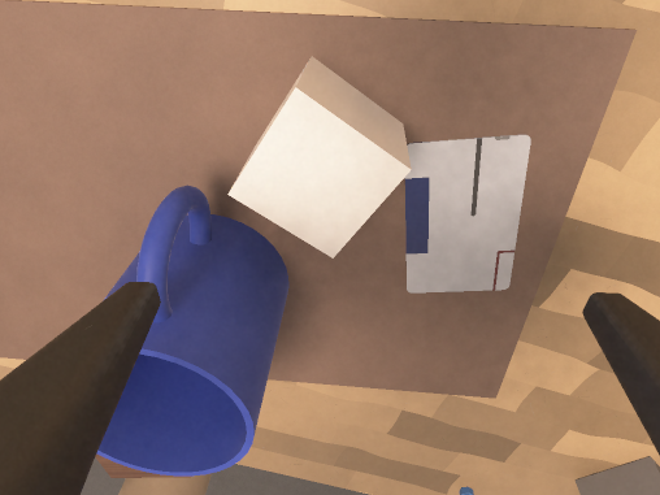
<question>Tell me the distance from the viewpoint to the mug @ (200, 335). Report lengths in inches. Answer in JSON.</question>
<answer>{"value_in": 6.5}</answer>
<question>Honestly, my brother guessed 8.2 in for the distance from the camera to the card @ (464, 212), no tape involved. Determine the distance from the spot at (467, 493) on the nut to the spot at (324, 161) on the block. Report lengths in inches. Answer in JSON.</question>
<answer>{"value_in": 12.5}</answer>
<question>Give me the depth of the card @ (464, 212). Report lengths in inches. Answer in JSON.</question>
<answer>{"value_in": 8.5}</answer>
